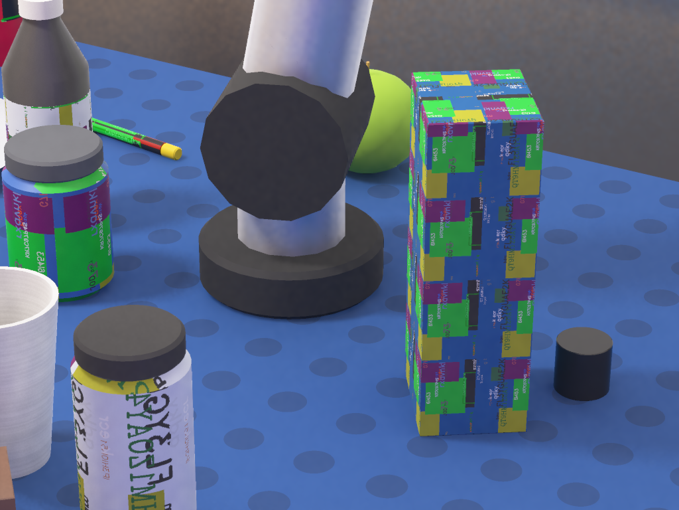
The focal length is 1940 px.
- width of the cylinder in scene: 34 mm
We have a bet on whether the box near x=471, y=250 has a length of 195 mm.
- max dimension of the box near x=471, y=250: 214 mm
